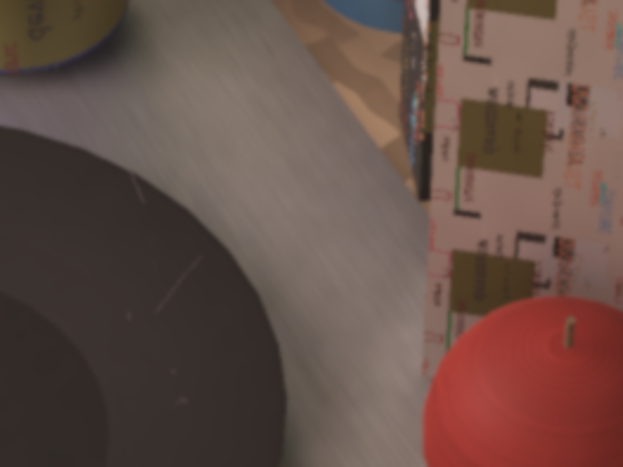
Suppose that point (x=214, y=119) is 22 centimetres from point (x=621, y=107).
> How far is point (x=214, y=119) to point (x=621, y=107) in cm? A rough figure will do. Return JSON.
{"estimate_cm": 22}
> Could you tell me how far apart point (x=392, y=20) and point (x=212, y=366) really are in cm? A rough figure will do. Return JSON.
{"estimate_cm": 19}
